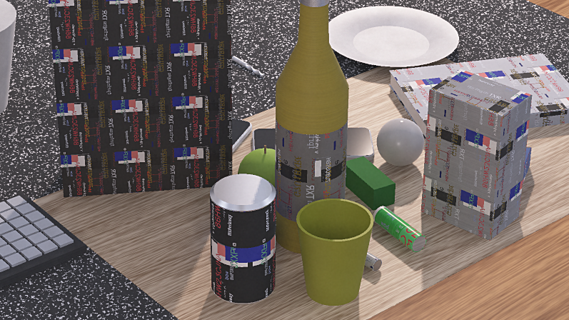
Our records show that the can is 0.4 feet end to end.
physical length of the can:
0.4 feet
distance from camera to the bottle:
4.6 feet
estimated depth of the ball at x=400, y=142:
5.2 feet
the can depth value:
4.4 feet
